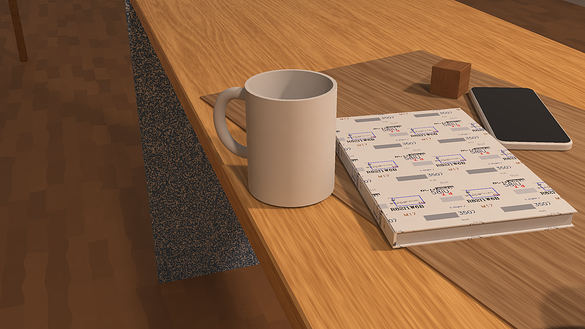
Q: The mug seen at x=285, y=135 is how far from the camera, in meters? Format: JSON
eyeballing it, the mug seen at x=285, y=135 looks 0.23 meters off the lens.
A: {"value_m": 0.48}
